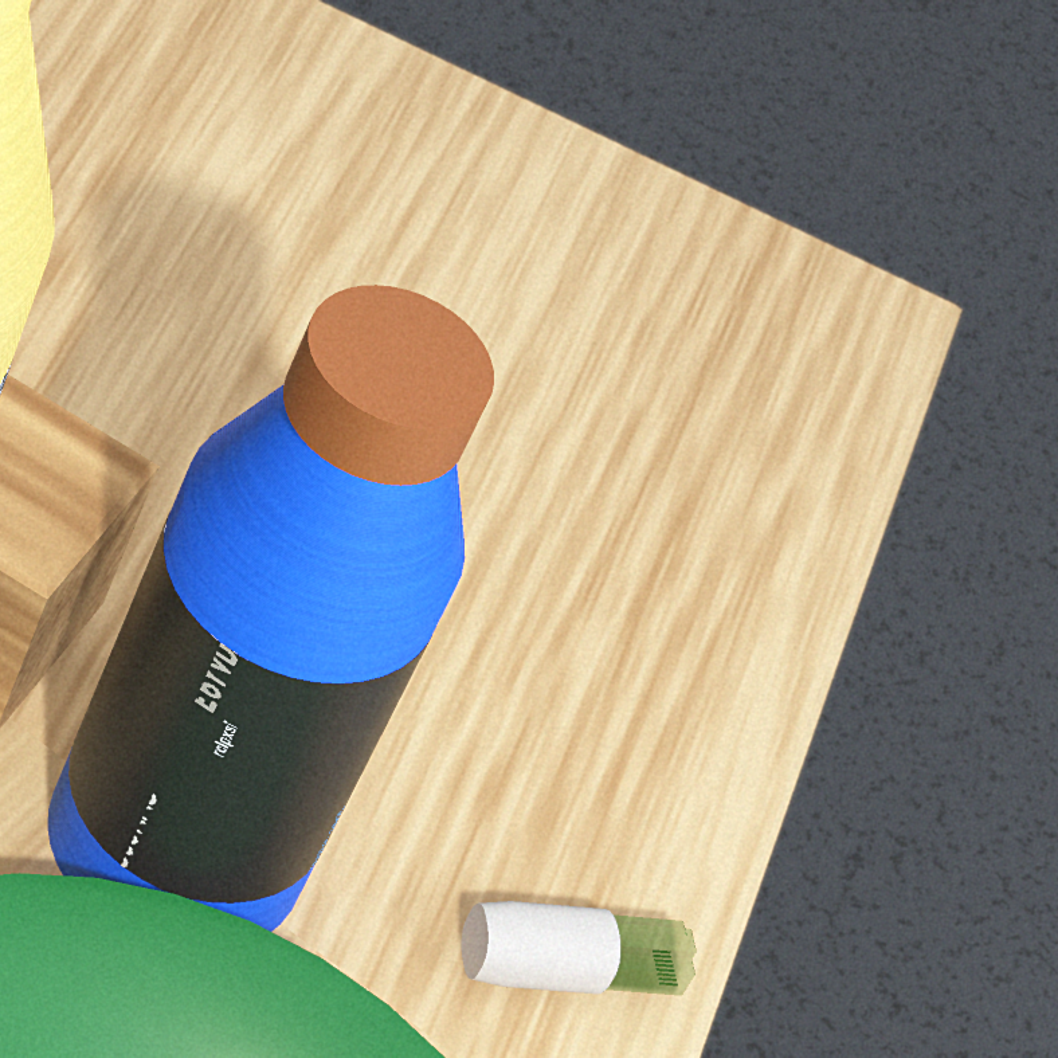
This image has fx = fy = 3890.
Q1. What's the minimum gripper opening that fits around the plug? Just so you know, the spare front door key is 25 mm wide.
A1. My estimate is 15 mm.

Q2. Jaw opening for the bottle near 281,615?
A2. I'd say 46 mm.

